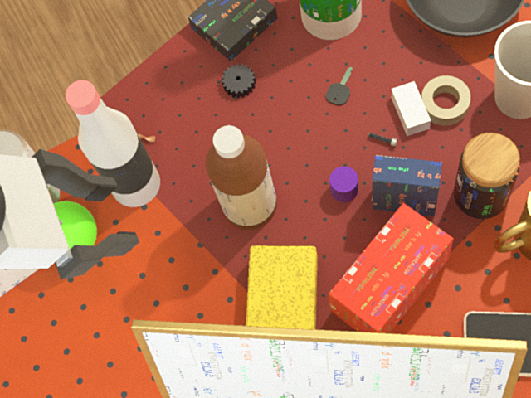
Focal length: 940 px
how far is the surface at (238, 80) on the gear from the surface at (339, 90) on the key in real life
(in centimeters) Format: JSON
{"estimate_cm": 12.4}
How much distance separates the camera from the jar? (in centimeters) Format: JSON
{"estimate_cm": 97.7}
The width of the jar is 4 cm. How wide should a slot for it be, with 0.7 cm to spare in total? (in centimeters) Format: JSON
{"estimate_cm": 4.7}
